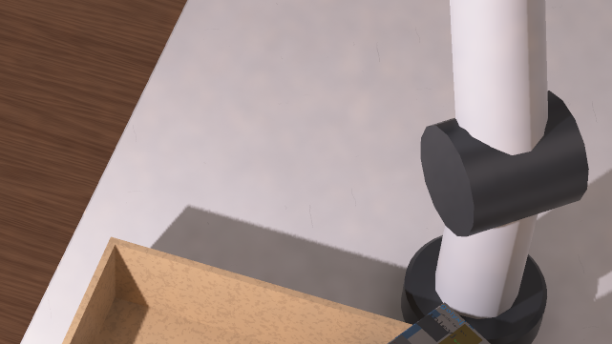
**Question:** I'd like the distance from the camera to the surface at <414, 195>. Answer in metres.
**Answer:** 1.89

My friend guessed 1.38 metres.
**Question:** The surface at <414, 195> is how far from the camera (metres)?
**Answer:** 1.89

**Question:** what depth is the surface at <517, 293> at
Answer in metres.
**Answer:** 1.78

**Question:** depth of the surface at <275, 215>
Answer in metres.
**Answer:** 1.86

